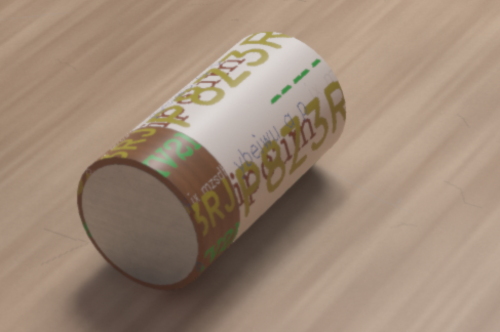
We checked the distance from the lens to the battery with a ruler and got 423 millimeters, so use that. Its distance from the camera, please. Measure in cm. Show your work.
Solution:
Depth ≈ 42.3 cm (from the question)
There's nothing to calculate: the depth is 42.3 cm.
